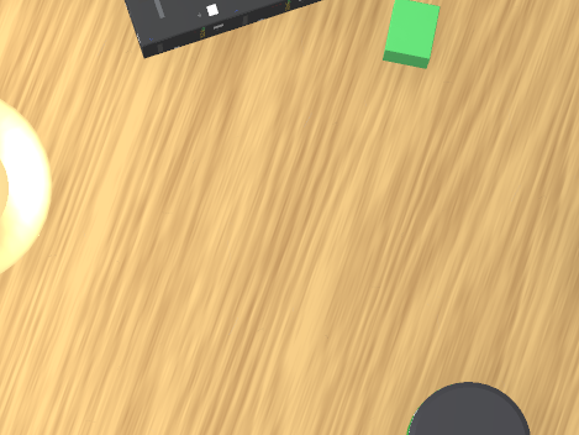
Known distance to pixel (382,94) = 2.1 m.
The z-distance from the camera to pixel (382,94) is 2.1 m.
